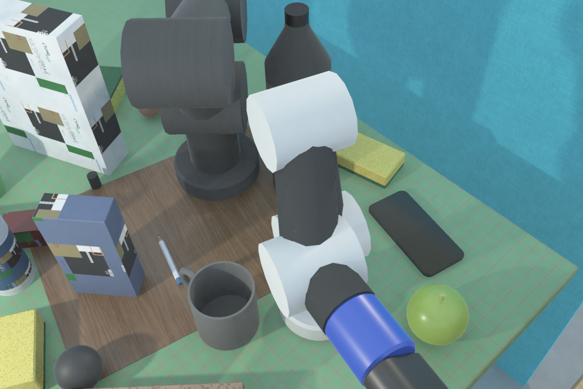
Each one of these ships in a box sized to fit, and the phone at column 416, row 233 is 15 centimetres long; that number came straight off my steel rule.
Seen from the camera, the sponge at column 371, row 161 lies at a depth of 96 centimetres.
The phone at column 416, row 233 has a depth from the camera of 89 centimetres.
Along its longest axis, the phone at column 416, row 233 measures 15 centimetres.
